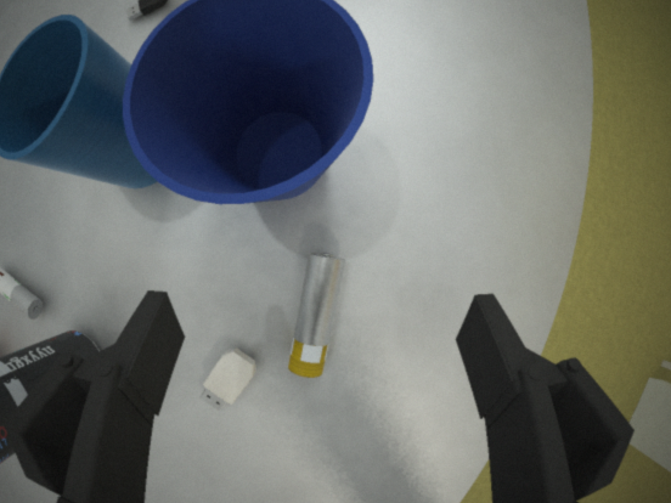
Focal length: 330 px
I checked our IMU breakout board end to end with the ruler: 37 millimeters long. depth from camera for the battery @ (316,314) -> About 174 millimeters
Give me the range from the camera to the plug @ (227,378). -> About 184 millimeters
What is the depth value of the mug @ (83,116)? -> About 93 millimeters
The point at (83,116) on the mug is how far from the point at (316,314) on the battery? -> About 148 millimeters
